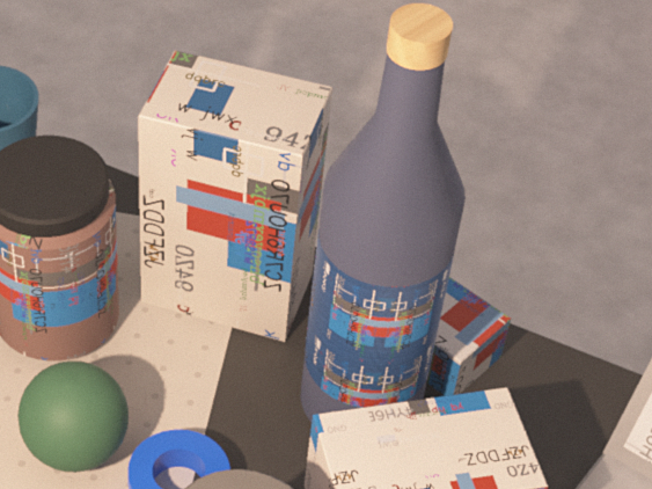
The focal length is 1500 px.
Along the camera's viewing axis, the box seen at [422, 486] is 0.83 m out.
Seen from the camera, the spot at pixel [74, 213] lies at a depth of 0.87 m.
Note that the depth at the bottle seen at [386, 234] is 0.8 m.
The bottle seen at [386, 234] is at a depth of 0.8 m.
